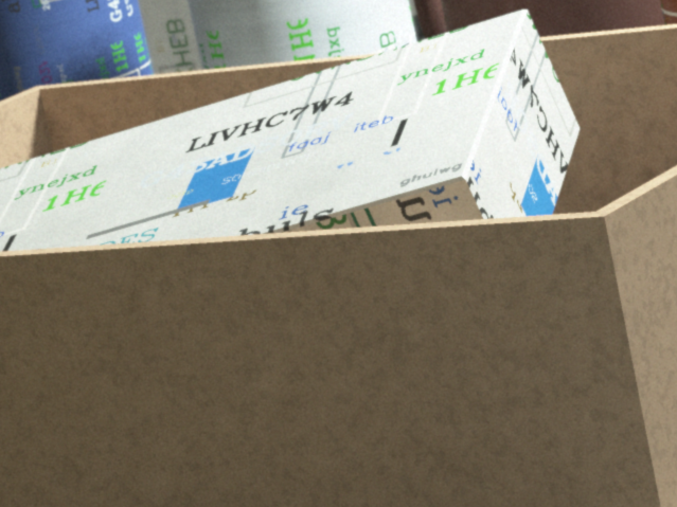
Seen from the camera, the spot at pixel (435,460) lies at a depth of 88.3 cm.
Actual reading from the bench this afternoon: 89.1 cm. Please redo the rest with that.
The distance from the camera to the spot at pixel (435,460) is 89.1 cm.
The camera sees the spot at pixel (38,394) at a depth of 94.7 cm.
